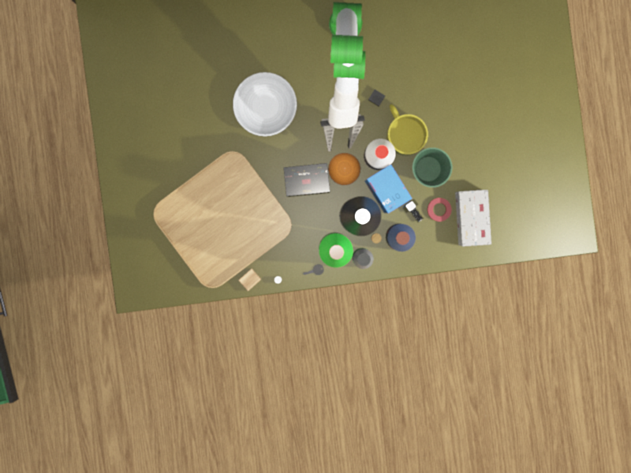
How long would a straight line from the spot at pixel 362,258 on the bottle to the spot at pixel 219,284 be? 0.36 m
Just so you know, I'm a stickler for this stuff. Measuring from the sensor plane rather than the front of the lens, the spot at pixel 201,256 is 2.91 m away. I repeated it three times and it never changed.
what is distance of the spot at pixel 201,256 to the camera 2.91 m
